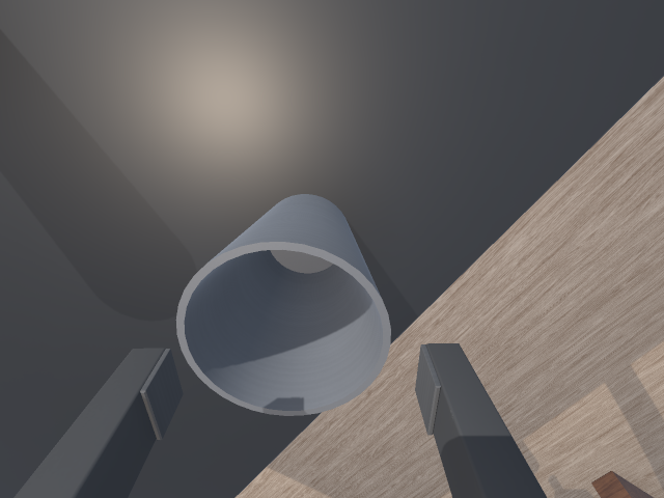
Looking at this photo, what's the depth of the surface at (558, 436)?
Along the camera's viewing axis, the surface at (558, 436) is 150 cm out.
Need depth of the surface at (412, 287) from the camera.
The surface at (412, 287) is at a depth of 24.1 cm.
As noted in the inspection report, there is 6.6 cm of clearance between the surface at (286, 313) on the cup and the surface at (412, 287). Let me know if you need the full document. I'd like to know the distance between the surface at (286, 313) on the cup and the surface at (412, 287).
Between the surface at (286, 313) on the cup and the surface at (412, 287), the distance is 6.6 cm.
